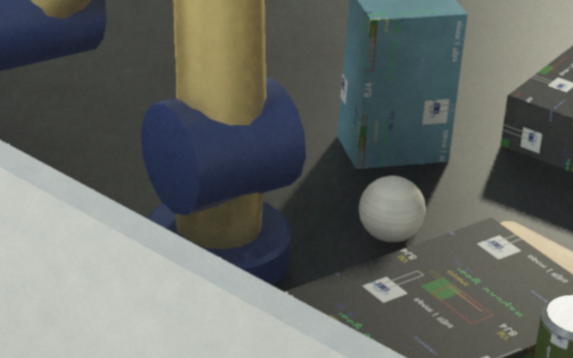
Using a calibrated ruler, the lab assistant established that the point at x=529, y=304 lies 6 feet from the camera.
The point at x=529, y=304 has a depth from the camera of 6 feet.
